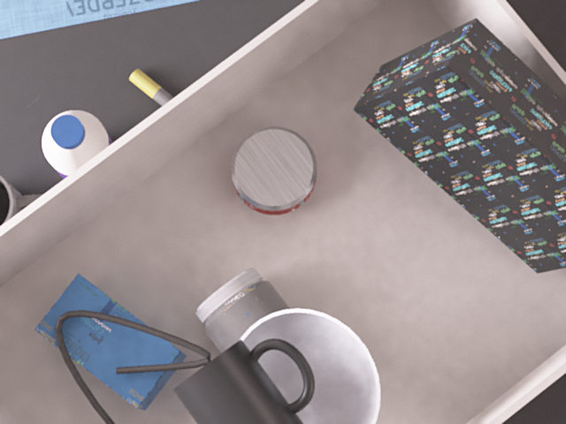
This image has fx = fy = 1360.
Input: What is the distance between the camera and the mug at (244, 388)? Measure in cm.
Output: approx. 115.1cm
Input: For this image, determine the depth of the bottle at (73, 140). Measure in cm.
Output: approx. 122.1cm
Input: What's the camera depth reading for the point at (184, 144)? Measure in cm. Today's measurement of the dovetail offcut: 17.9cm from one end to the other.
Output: approx. 135cm
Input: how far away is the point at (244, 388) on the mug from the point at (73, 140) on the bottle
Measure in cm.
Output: approx. 27.3cm
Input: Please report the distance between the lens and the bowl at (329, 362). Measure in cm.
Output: approx. 123.4cm
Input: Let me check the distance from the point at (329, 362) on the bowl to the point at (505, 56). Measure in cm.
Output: approx. 31.7cm
